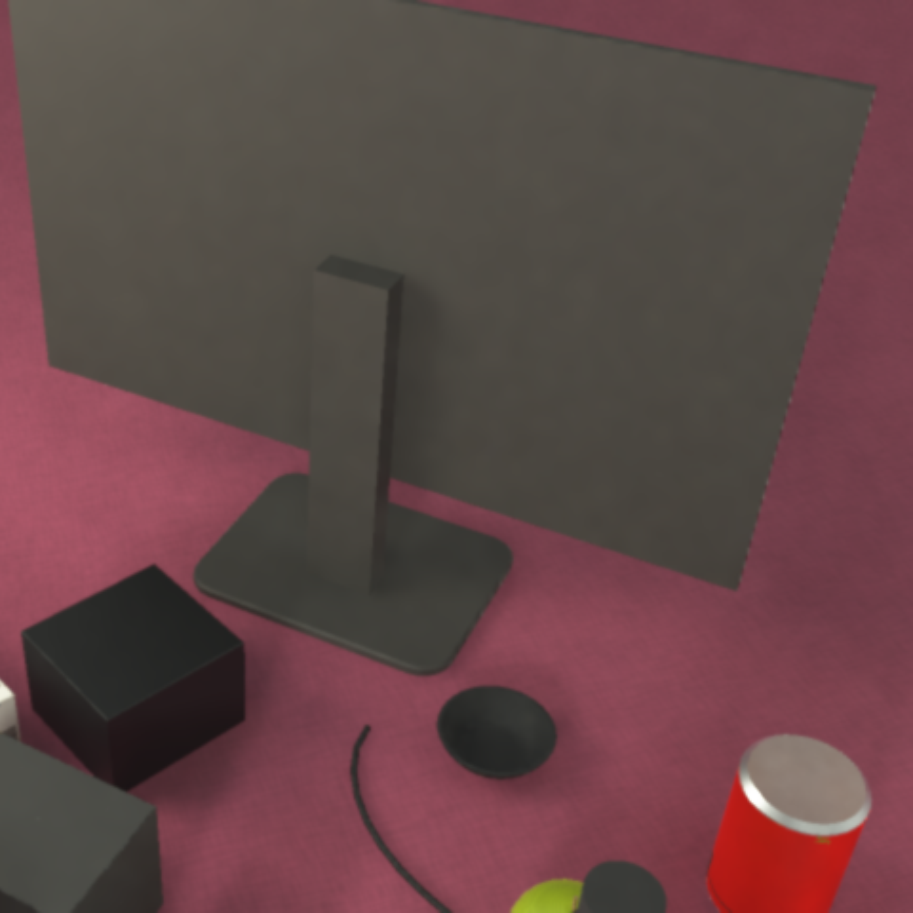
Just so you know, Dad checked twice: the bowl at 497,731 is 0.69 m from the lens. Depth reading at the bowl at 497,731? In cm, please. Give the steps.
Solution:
Distance: about 69.0 cm (given)
There's nothing to calculate: the depth is 69.0 cm.
